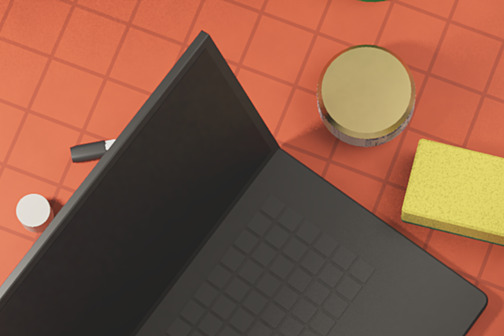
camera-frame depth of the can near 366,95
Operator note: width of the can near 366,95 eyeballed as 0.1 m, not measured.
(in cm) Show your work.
Physical span ~ 8.3 cm
Edges: (317, 95), (414, 95)
Apparent span = 414 - 317 = 97 px
Focal length ~ 2020 px
Distance = focal length * physical span / apparent span = 2020 * 8.3 / 97 = 172.8 cm
